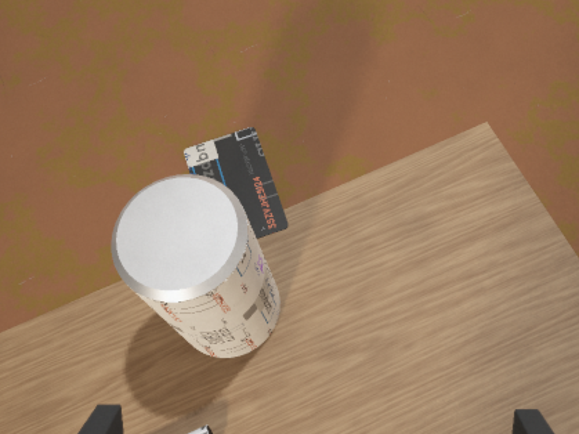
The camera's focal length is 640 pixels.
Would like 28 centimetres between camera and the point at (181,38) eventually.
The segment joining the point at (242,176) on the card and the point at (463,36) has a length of 20 centimetres.
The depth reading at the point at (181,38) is 51 centimetres.
